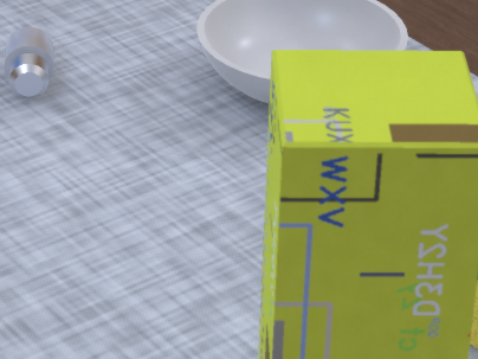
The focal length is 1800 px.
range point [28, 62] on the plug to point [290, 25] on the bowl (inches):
5
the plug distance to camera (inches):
29
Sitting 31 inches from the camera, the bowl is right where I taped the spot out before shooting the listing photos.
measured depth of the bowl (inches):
31
